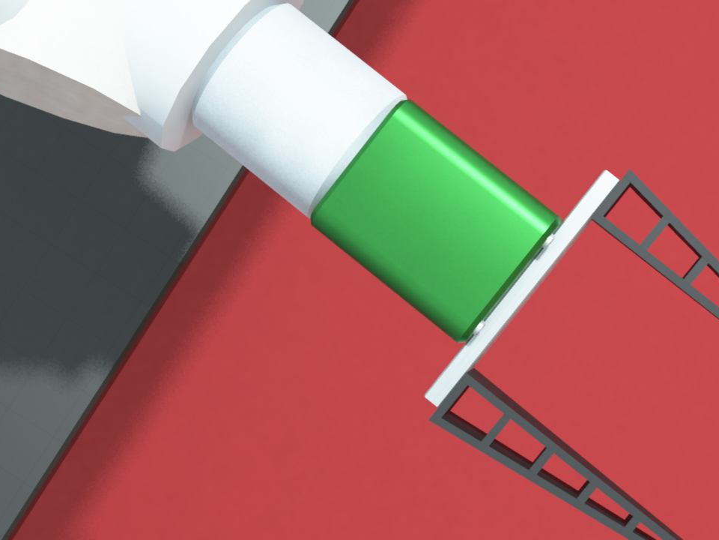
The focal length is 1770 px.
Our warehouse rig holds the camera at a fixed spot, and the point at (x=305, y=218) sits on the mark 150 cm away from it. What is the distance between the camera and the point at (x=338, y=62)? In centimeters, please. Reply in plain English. 58.7 cm from the camera.
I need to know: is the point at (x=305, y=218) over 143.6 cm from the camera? Yep.
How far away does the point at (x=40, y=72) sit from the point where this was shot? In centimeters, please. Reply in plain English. The camera is 57.8 cm from the point at (x=40, y=72).
